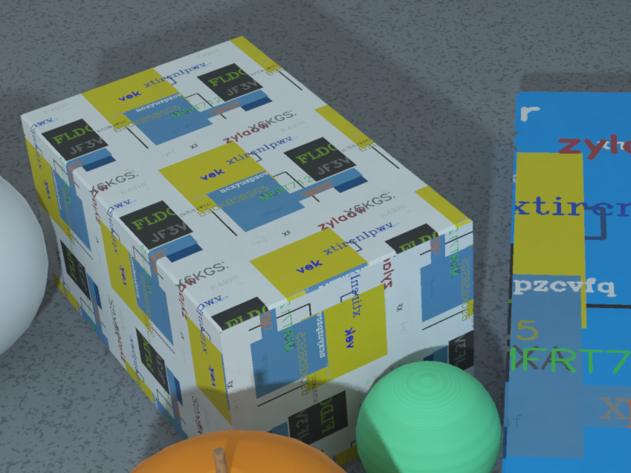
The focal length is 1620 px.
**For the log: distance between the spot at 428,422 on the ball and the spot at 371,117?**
20.8 centimetres

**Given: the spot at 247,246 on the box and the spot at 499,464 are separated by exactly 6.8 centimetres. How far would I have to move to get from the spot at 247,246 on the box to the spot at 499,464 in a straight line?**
6.8 centimetres

